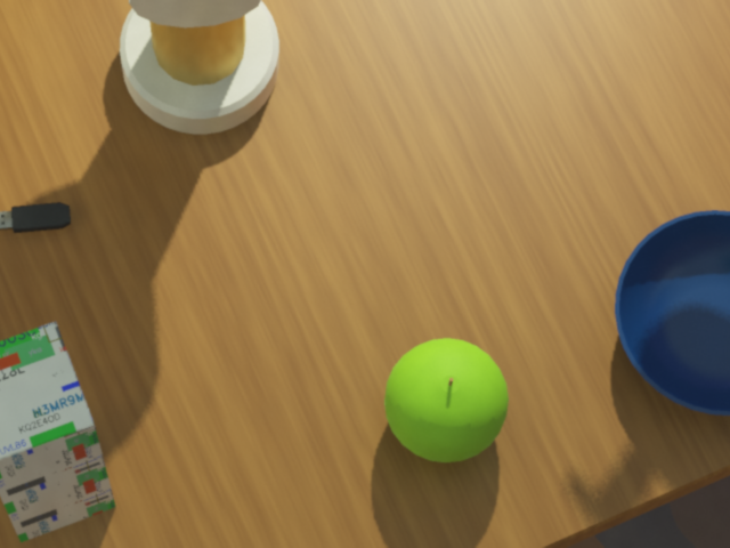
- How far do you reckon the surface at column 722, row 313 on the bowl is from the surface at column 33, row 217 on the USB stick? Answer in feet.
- 1.5 ft
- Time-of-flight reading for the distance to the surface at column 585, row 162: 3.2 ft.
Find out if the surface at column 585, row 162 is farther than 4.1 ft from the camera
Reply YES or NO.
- NO
